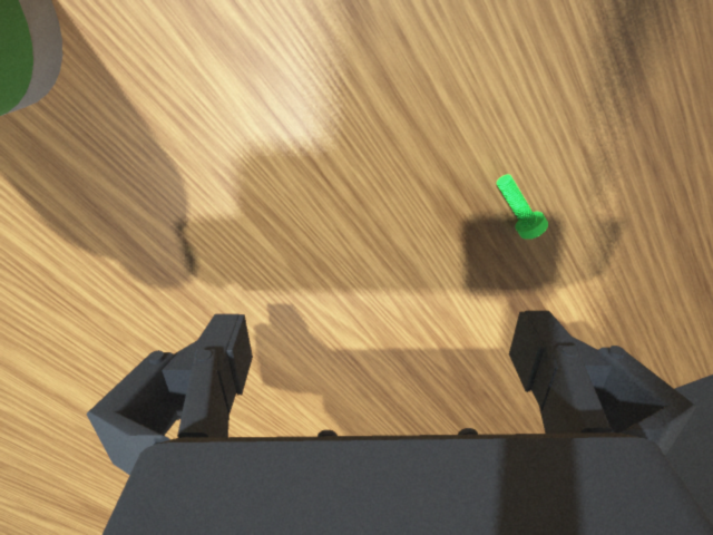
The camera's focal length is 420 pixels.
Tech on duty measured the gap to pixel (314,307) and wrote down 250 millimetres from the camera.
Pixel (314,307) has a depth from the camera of 250 millimetres.
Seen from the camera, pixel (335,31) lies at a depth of 171 millimetres.
